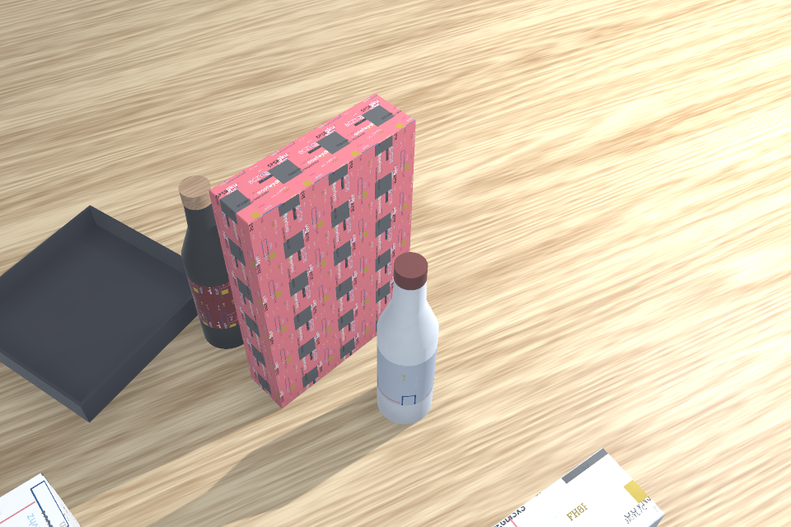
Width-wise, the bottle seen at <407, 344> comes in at 5.7 cm.
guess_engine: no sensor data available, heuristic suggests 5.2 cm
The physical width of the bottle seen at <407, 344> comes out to 5.7 cm.
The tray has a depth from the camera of 94.1 cm.
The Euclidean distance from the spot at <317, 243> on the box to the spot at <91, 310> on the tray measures 36.7 cm.
